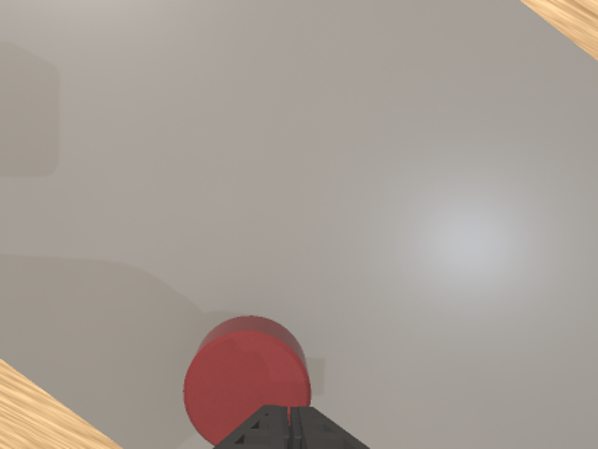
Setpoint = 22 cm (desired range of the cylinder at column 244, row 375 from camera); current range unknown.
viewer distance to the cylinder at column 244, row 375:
17 cm
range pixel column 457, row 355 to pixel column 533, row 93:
9.3 cm
